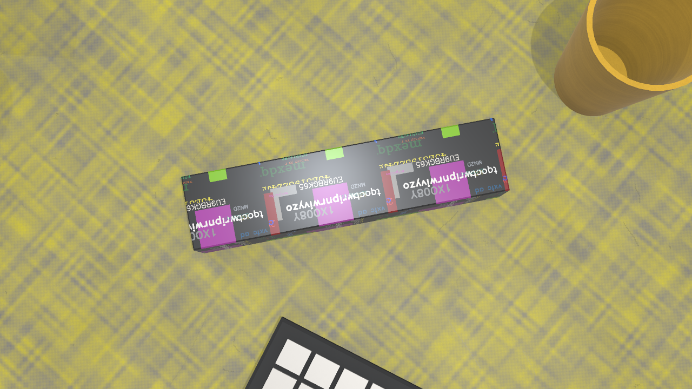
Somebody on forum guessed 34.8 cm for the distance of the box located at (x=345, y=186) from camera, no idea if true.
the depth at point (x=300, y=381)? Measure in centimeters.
Around 50.9 cm
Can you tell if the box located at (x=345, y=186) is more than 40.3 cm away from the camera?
Yes
